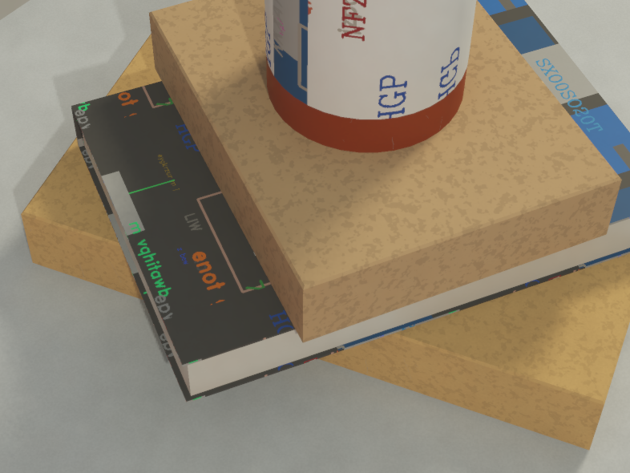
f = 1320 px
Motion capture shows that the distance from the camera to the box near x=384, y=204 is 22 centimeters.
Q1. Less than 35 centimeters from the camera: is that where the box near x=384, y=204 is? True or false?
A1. True.

